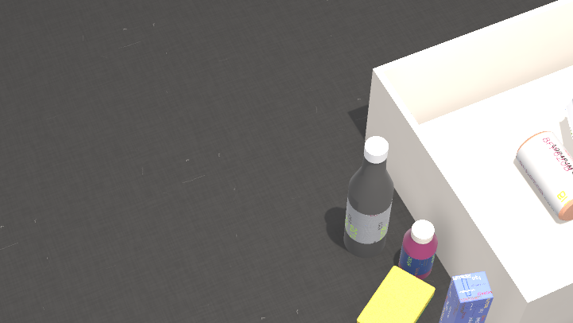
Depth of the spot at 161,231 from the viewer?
Roughly 1.49 m.
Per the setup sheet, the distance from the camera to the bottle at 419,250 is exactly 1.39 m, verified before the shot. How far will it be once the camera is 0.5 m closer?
That would be 0.89 m.
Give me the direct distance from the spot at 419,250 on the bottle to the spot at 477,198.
0.18 m
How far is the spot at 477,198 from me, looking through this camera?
1.53 m from the camera.
